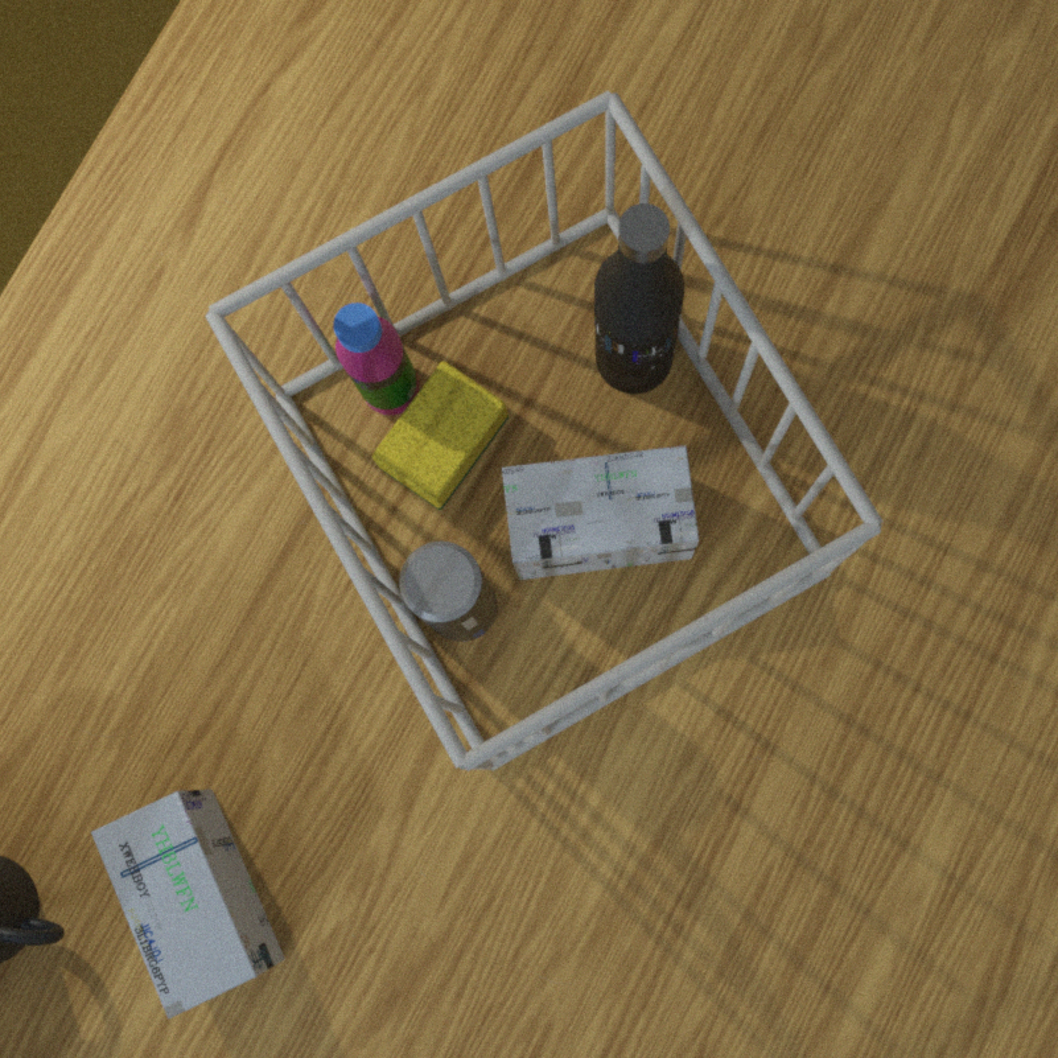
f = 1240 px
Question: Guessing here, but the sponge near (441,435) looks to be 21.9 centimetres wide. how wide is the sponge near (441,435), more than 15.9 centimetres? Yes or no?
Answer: No

